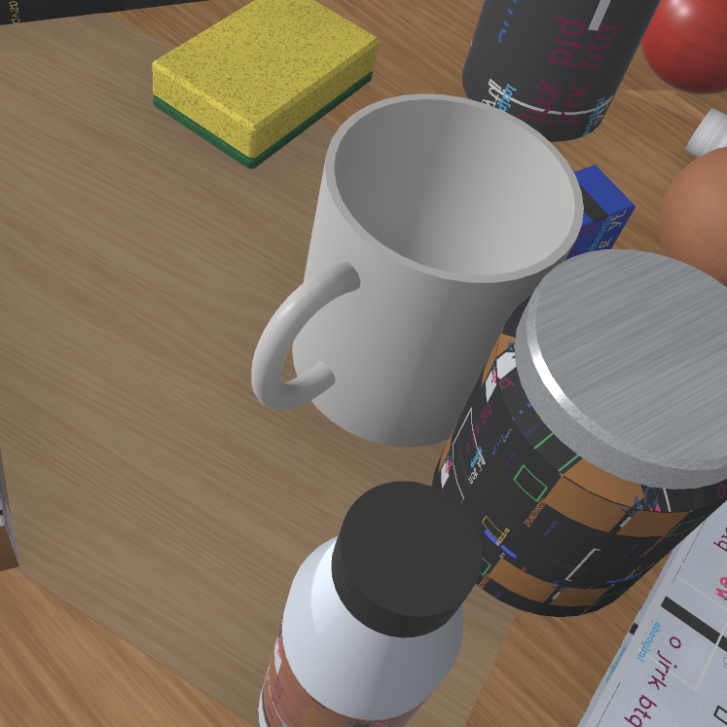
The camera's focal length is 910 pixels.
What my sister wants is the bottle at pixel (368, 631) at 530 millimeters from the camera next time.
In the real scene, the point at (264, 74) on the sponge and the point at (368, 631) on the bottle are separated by 311 millimeters, point to point.
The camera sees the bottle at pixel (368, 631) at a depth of 195 millimeters.
